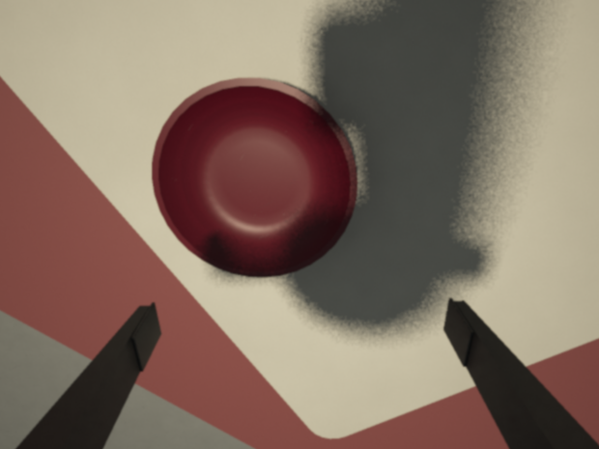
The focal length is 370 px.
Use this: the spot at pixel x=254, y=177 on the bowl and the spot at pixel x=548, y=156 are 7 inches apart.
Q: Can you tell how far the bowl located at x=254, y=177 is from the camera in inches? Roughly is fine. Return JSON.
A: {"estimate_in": 9}
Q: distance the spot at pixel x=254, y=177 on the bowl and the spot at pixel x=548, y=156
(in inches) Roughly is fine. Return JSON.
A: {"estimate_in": 7}
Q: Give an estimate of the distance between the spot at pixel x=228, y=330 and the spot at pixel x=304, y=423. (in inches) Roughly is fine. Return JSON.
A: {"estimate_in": 5}
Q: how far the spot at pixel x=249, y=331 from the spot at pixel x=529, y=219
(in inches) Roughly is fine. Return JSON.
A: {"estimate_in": 8}
